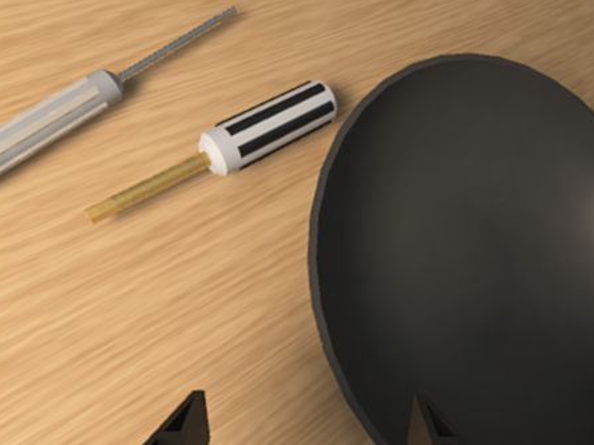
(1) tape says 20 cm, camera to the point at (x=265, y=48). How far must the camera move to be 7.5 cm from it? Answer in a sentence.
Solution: It works out to 12.5 cm.
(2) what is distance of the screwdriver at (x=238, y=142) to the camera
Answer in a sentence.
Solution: The camera sees the screwdriver at (x=238, y=142) at a depth of 16.6 cm.
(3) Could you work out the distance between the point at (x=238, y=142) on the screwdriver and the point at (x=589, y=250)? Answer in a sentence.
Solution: A straight line from the point at (x=238, y=142) on the screwdriver to the point at (x=589, y=250) would be 18.2 cm long.
